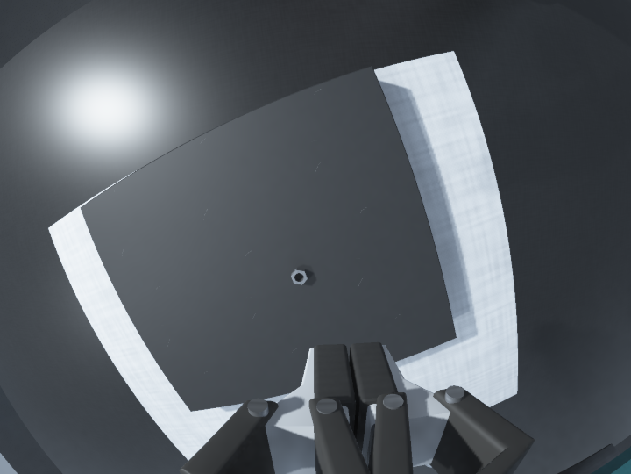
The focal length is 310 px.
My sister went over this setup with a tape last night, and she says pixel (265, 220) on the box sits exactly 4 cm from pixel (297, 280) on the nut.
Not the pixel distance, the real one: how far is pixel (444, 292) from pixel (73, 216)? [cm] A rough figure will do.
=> 29 cm.
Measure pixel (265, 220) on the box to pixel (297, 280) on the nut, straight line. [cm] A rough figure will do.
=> 4 cm.
